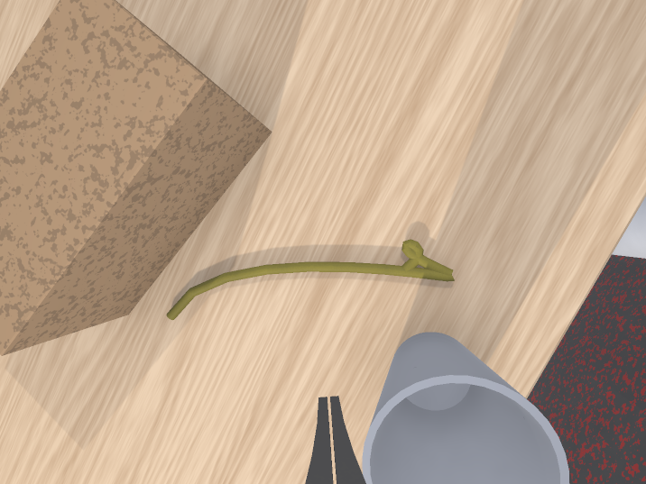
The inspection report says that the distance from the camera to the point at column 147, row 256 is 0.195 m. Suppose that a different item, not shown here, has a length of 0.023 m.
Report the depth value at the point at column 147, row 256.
0.195 m.

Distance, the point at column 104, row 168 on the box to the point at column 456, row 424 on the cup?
~0.184 m.

